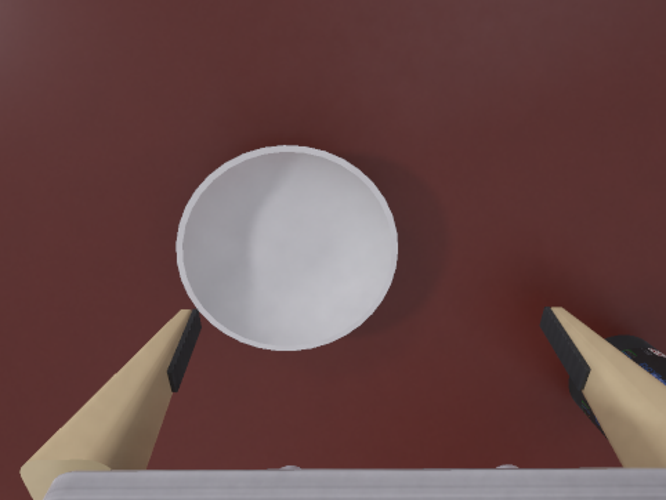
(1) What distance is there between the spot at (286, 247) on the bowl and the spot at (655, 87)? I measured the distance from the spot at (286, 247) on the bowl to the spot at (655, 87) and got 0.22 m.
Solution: 0.22 m
